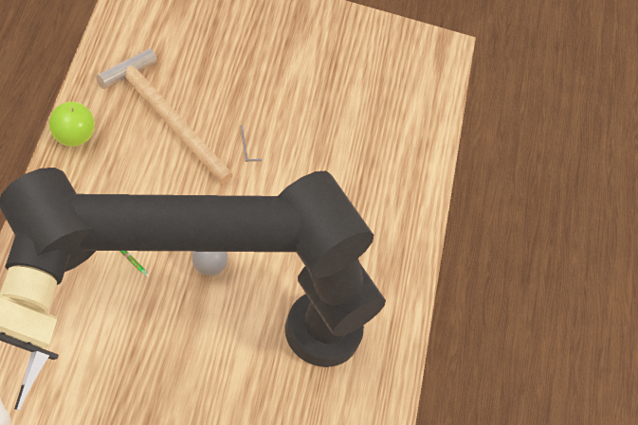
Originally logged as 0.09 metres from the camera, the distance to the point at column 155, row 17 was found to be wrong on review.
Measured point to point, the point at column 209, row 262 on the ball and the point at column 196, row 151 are 0.23 metres apart.
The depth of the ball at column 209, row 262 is 1.74 metres.
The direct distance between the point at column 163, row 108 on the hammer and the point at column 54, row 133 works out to 0.19 metres.
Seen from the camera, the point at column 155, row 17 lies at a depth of 2.05 metres.
